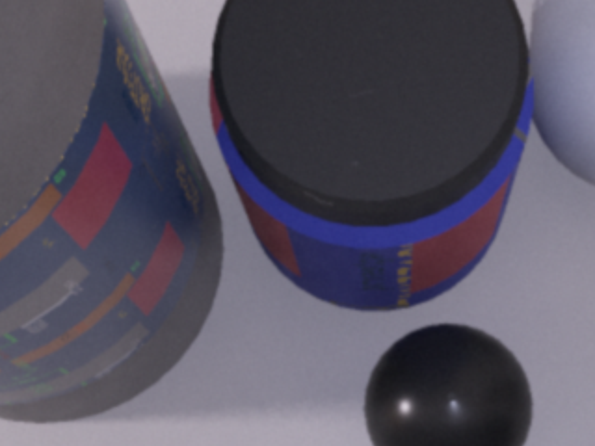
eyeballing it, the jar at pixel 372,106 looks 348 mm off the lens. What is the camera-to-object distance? 278 mm.
